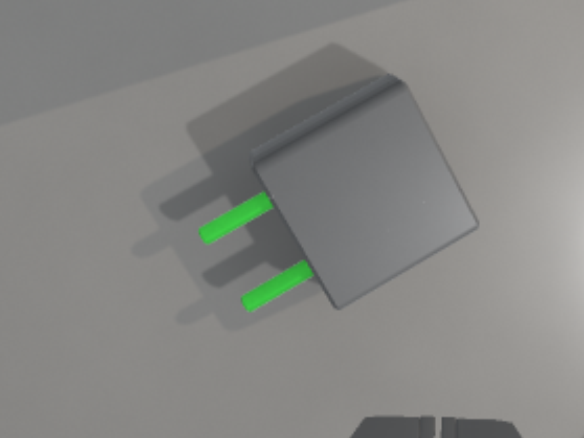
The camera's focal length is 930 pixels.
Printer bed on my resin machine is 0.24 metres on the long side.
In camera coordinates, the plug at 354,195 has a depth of 0.21 metres.
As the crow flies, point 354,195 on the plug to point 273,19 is 0.04 metres.
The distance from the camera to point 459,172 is 0.23 metres.
